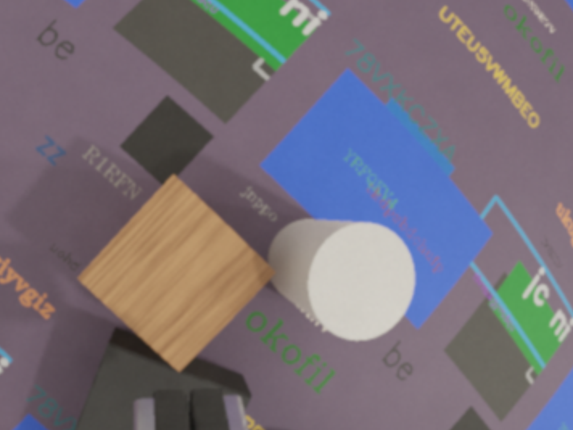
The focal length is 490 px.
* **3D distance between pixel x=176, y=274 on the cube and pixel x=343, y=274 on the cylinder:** 0.04 meters
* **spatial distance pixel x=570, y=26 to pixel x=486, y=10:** 0.06 meters
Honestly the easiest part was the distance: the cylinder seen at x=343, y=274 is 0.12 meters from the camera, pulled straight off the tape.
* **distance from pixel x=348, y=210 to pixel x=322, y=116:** 0.03 meters
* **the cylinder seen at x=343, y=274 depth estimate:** 0.12 meters
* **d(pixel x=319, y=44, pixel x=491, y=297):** 0.12 meters
